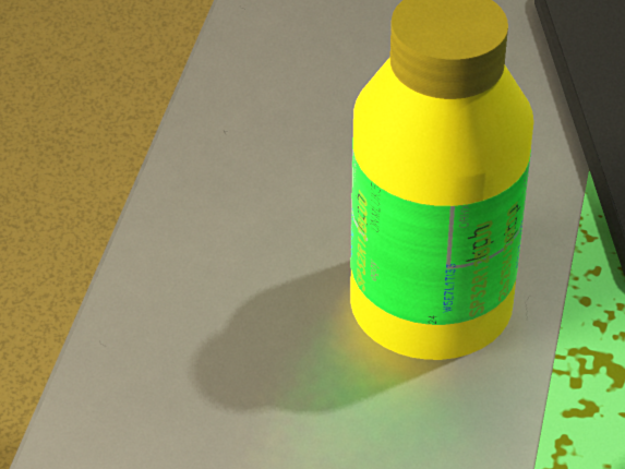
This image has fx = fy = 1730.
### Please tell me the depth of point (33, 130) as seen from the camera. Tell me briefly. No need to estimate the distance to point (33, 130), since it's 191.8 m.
It looks closer to 191.8 cm, so I'd double-check that 191.8 m.

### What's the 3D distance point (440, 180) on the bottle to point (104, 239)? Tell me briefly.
Straight line: 137.2 cm.

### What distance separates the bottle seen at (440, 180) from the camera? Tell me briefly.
Its depth is about 44.8 cm.

